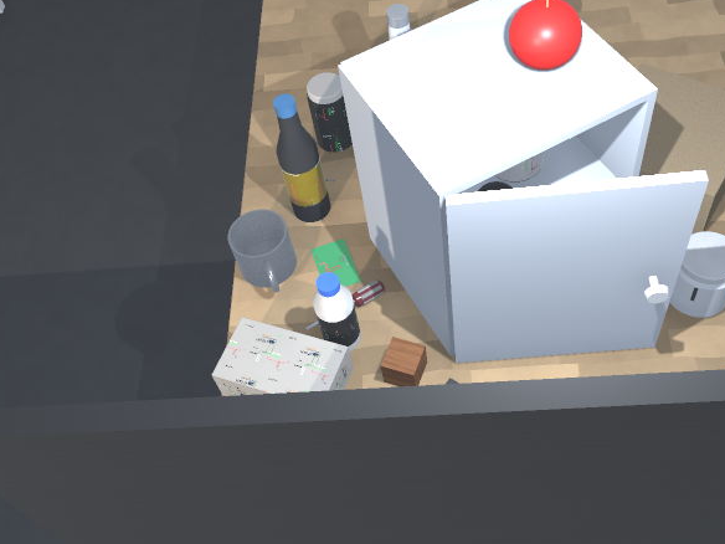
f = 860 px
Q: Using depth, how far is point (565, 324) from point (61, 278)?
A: 57 in.
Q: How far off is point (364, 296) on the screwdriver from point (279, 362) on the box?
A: 6.6 in.
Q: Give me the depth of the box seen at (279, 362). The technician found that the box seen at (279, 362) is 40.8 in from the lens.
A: 40.8 in.
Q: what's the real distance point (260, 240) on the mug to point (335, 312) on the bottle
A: 9.3 in.
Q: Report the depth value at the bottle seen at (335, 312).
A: 40.2 in.
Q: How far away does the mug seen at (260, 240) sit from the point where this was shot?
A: 47.4 in.
